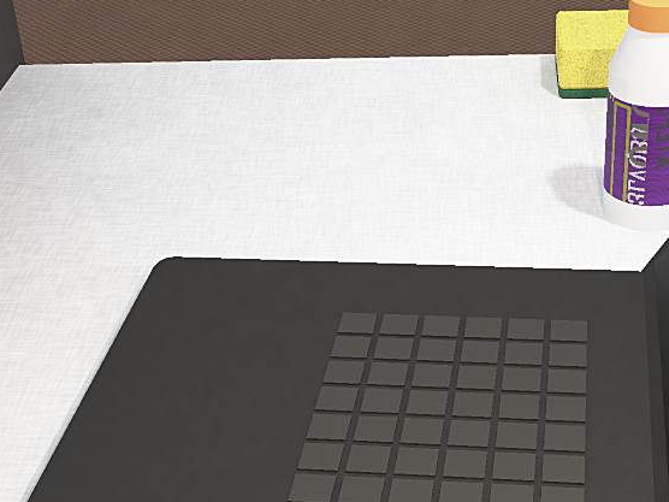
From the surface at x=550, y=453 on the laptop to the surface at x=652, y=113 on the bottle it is 210 millimetres.
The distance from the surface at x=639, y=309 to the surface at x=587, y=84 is 258 millimetres.
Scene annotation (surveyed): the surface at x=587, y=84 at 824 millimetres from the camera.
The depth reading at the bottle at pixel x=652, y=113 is 652 millimetres.
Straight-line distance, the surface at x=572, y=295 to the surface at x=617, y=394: 78 millimetres.
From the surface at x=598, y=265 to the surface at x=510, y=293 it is 64 millimetres.
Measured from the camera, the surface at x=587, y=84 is 824 millimetres away.
